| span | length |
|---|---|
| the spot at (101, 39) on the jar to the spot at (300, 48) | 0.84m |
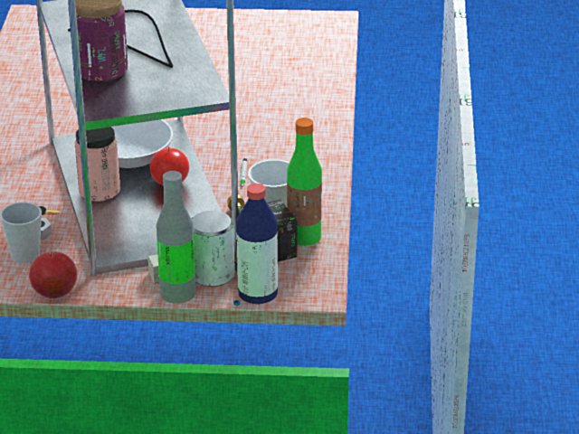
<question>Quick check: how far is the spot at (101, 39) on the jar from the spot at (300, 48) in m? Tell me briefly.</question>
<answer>0.84m, as you mentioned.</answer>
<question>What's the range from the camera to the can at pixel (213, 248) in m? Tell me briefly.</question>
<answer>Depth: 2.87m.</answer>
